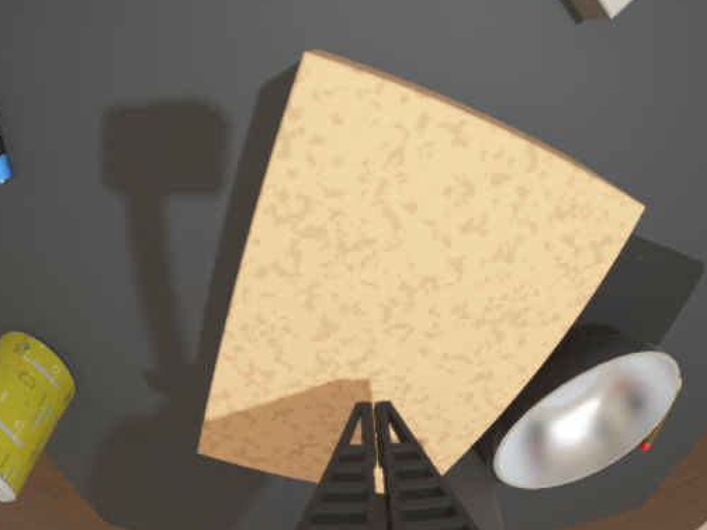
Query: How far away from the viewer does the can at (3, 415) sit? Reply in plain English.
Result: Looks like 17.6 cm.
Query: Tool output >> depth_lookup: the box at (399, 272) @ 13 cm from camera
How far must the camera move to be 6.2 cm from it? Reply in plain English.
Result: That comes to 6.8 cm.
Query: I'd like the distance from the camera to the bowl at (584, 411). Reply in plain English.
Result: The camera is 27.2 cm from the bowl at (584, 411).
